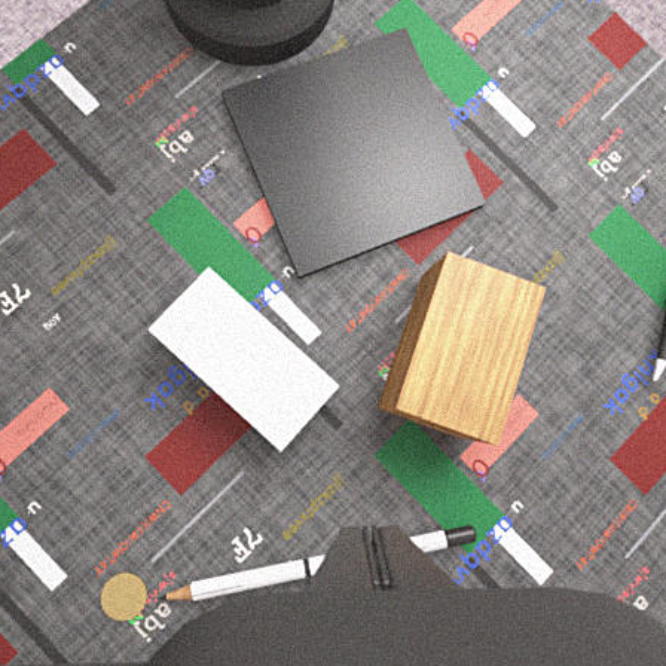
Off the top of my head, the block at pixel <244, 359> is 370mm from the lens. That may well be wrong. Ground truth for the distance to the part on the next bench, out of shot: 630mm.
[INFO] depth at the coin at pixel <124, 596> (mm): 262
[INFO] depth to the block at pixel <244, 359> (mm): 251
